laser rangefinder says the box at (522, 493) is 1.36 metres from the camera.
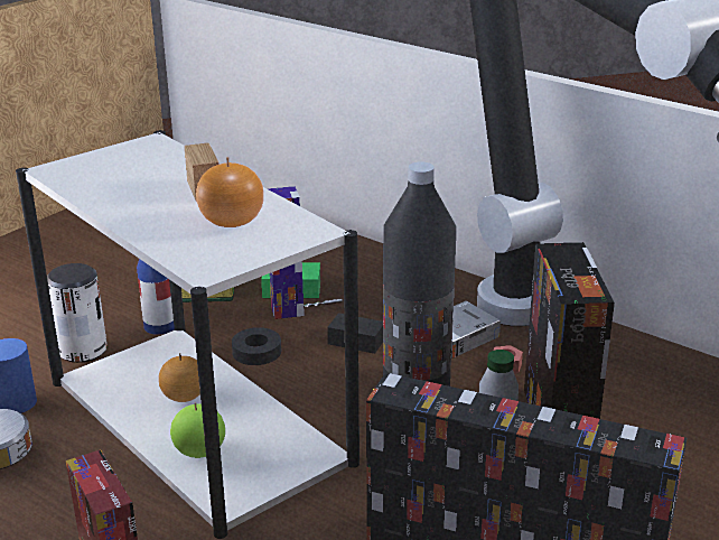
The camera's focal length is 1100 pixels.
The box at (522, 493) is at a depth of 1.36 metres.
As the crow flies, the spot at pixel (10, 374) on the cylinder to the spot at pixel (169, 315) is 0.33 metres.
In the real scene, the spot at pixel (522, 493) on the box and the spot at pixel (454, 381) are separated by 0.51 metres, point to point.
